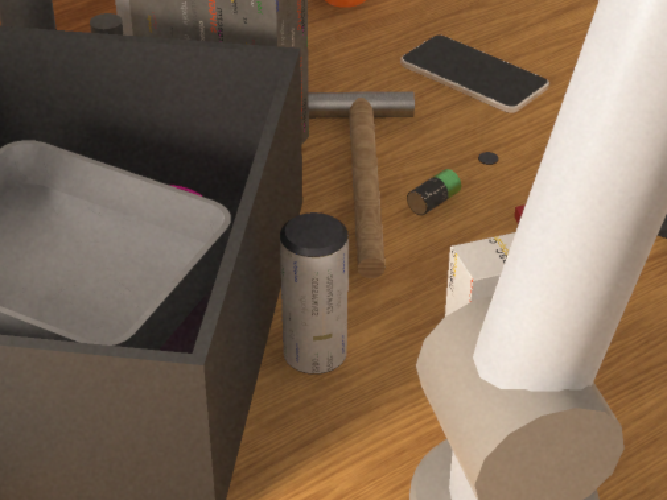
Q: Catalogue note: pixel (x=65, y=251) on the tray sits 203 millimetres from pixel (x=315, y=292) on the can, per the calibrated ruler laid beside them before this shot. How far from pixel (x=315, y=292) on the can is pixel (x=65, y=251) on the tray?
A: 203 millimetres
